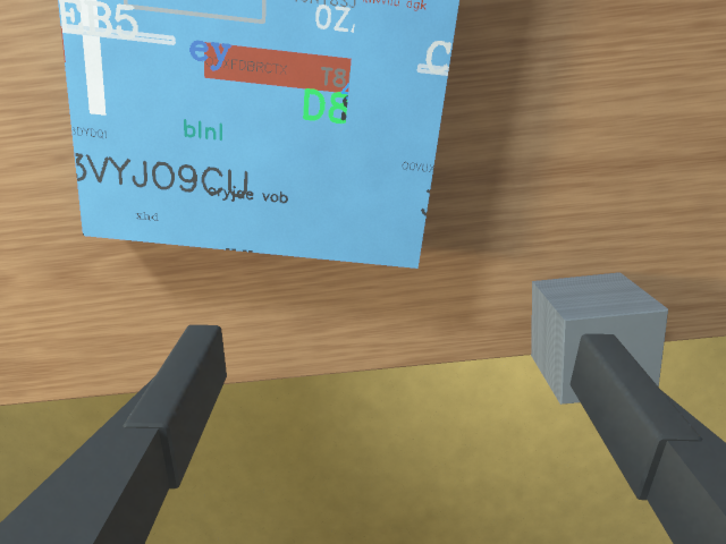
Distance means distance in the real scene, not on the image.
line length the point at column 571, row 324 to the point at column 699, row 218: 96 mm
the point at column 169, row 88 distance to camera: 203 mm
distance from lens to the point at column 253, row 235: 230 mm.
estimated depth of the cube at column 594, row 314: 225 mm
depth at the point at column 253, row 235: 230 mm
